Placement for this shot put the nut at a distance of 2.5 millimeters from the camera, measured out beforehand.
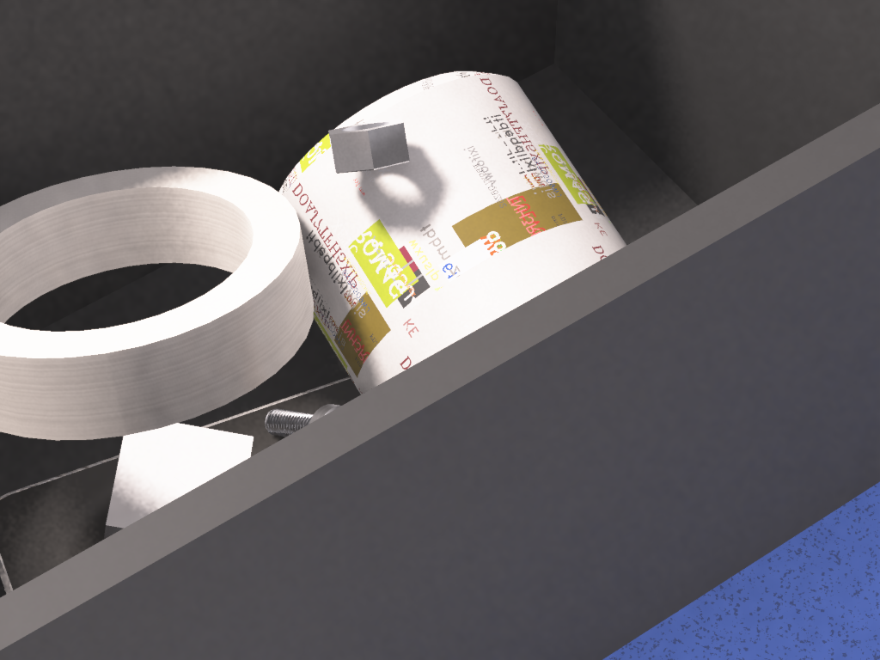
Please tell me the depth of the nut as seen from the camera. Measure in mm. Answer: 2.5 millimeters can't be right. It looks like about 553 millimeters.
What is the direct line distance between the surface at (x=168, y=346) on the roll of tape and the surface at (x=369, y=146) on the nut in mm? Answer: 74 millimeters
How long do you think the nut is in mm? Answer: 19 millimeters
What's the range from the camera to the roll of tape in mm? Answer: 529 millimeters
